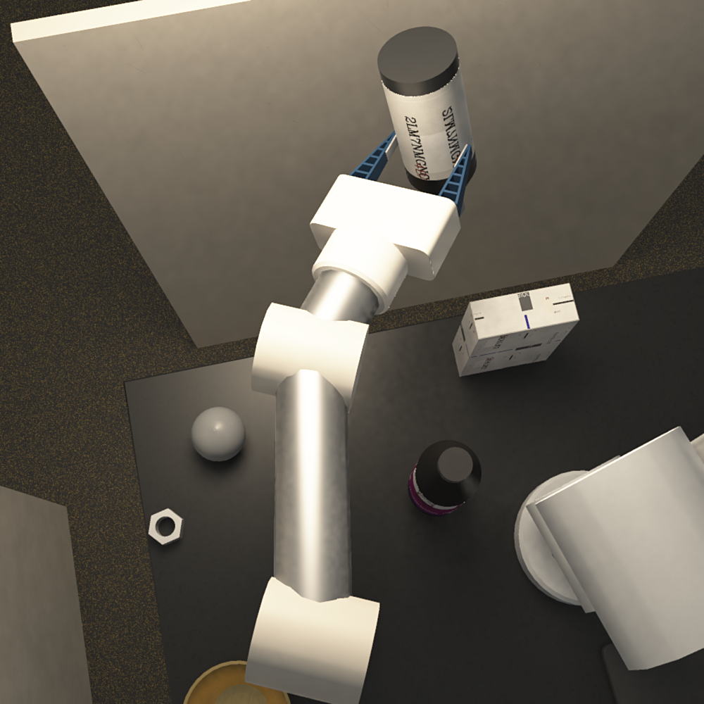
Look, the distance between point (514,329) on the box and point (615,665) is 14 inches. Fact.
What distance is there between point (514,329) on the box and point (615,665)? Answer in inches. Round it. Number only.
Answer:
14
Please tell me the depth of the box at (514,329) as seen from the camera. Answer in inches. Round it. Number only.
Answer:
35
